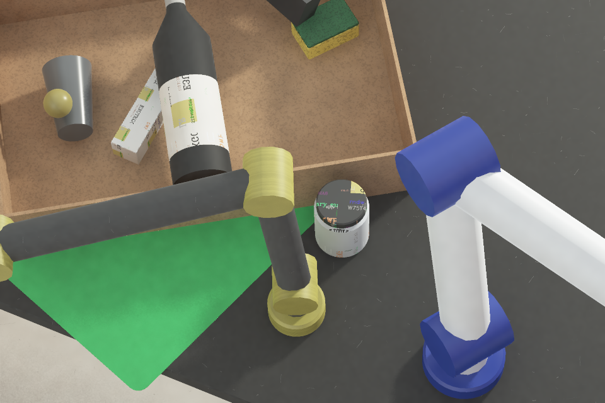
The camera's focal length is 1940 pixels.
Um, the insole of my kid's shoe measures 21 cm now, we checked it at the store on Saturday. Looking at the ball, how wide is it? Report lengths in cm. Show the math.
Distance ~ 283.9 cm
Edge pixels: (43, 103), (72, 103)
Size in pixels = 72 - 43 = 29 px
Real size = distance * size in pixels / focal length = 283.9 * 29 / 1940 = 4.2 cm
